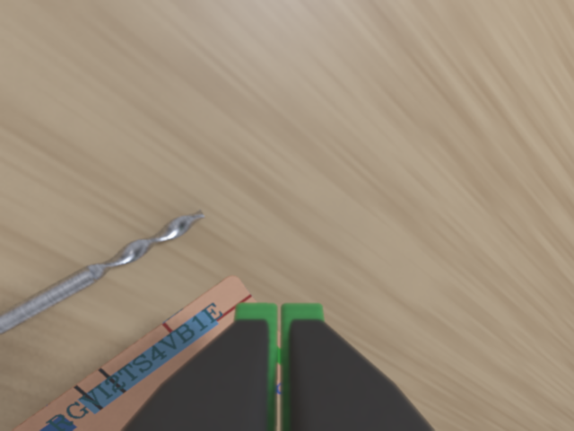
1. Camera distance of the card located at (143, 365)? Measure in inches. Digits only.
4.9
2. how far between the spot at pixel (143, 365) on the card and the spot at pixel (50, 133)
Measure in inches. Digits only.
3
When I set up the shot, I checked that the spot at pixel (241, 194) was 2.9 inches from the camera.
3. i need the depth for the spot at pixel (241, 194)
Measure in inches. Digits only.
2.9
